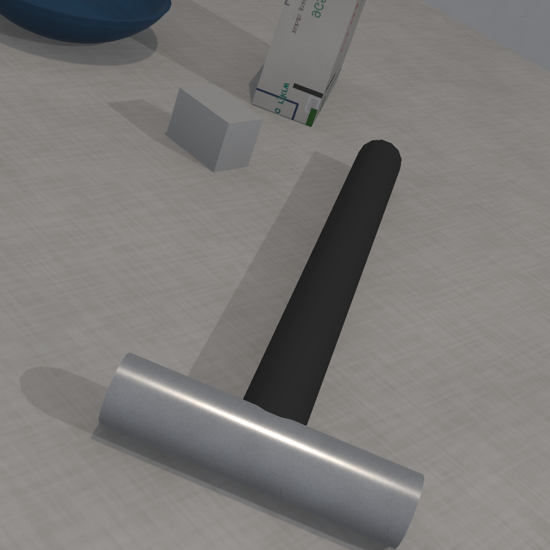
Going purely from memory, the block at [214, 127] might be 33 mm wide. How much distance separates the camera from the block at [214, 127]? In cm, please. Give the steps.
Actual size ≈ 4.9 cm
Opposite edges: (176, 101), (251, 154)
Apparent size = √((251 − 176)² + (154 − 101)²) = 92 px
Focal length ≈ 1110 px
Distance from the camera = focal length × actual size ÷ apparent size = 1110 × 4.9 ÷ 92 = 59.1 cm
